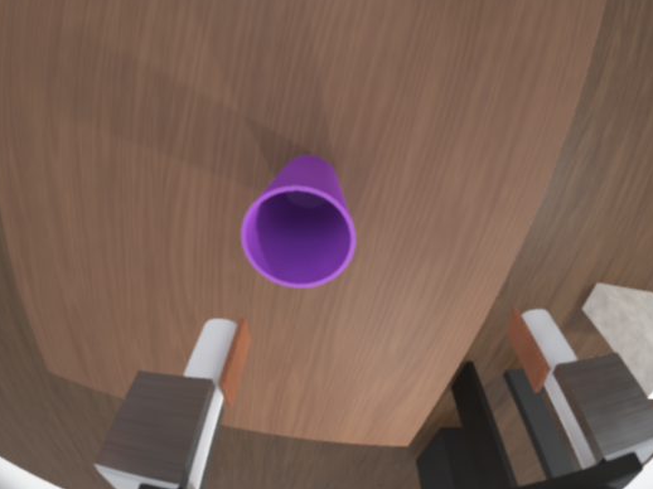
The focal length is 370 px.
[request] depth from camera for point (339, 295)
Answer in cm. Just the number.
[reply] 40.9
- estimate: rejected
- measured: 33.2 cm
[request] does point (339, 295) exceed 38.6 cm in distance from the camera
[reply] No.
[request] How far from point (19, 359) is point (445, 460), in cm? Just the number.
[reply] 216.1
